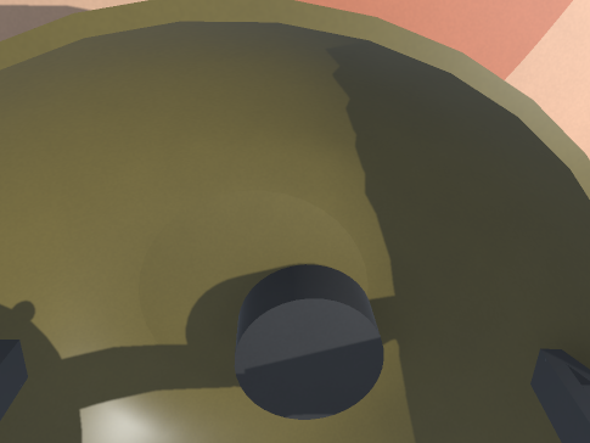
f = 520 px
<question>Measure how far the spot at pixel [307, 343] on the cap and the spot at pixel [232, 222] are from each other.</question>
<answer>1.3 inches</answer>
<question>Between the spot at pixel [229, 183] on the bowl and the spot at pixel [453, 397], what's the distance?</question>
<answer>3.1 inches</answer>
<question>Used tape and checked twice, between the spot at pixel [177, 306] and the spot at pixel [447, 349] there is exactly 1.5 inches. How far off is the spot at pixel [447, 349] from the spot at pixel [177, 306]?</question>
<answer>1.5 inches</answer>
